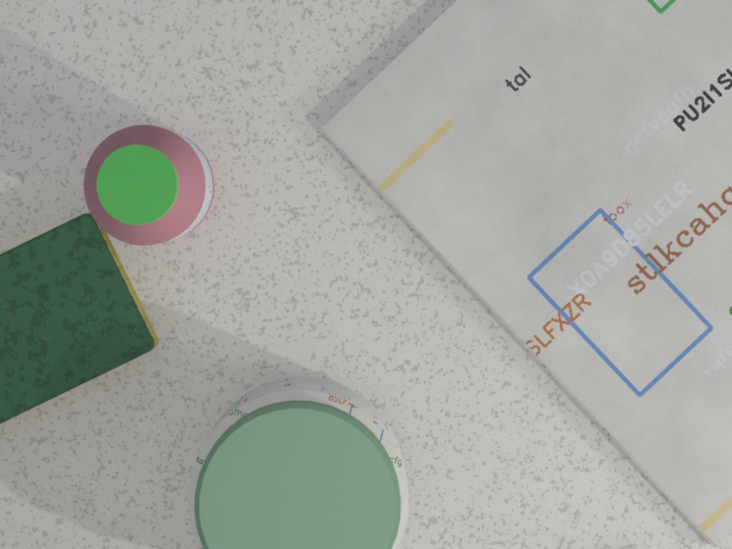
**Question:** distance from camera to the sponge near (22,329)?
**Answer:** 0.993 m

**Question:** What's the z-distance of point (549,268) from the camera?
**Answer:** 1.012 m

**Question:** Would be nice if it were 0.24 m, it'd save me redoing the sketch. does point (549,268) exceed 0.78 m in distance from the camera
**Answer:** yes

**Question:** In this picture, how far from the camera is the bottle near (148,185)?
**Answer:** 0.915 m

